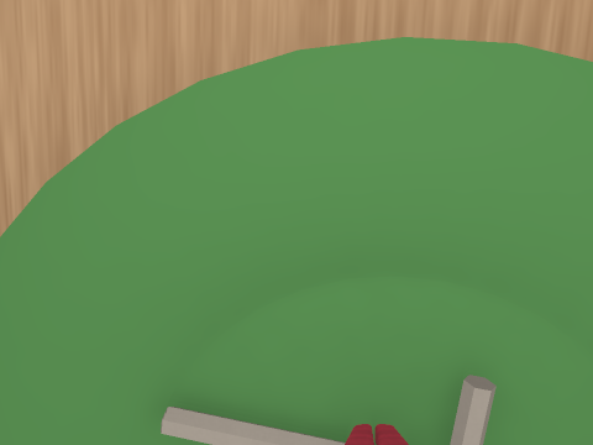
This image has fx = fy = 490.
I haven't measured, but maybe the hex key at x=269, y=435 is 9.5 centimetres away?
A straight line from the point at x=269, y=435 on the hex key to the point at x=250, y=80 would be 6.7 centimetres long.
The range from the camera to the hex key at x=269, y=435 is 9.8 centimetres.
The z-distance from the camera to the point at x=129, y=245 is 9.1 centimetres.
